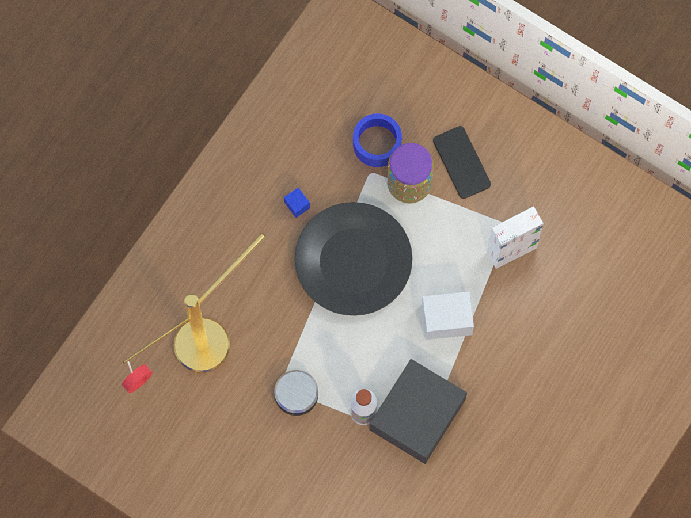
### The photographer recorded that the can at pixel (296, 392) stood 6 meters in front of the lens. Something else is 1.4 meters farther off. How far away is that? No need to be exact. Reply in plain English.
Going by the figure you gave, it's 7.4 meters.

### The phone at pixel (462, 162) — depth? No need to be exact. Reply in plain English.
It's 6.2 meters away.

